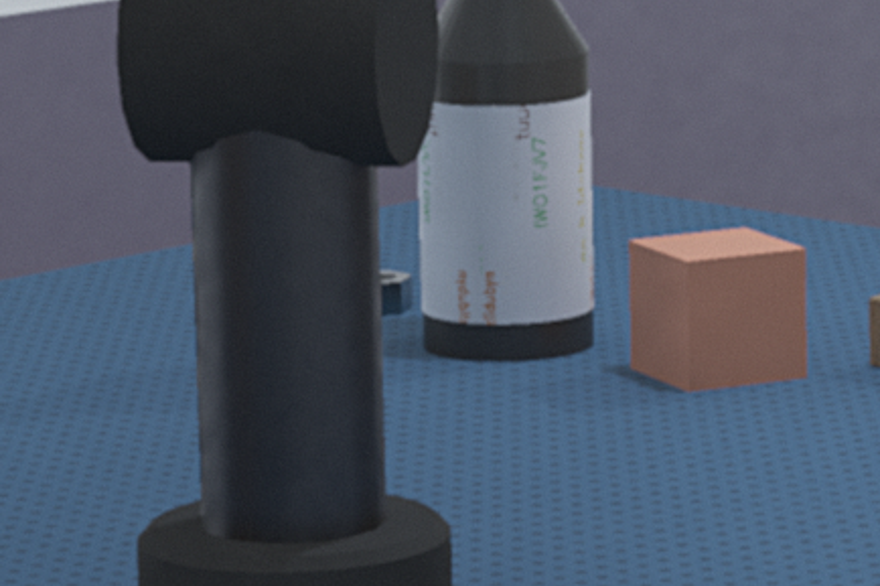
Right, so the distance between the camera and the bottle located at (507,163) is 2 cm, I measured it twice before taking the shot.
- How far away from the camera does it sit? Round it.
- 2 cm can't be right. It looks like about 2m.
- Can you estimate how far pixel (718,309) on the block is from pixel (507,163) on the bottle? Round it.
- It comes to 0.1m.
